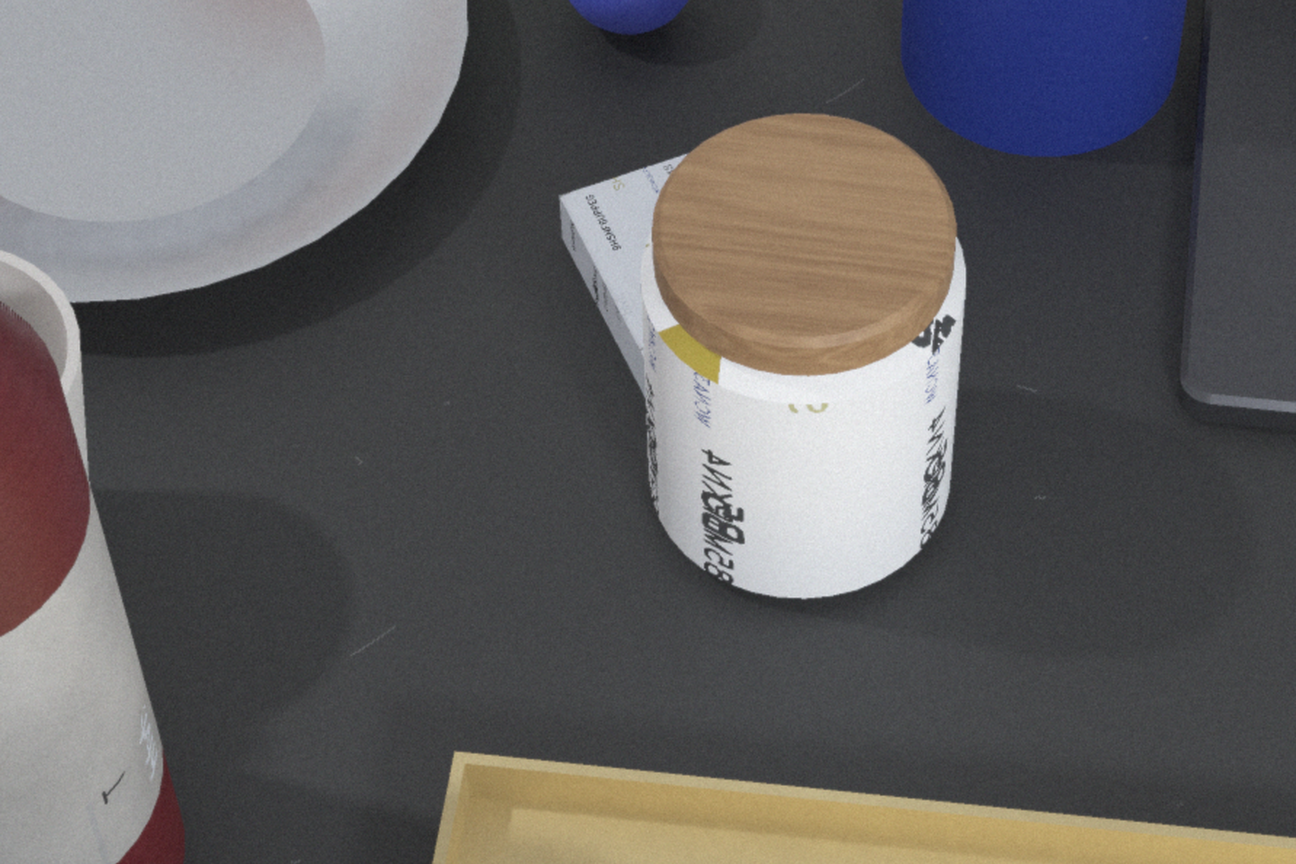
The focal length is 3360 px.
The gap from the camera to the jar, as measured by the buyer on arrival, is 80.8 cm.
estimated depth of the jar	80.8 cm
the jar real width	7.9 cm
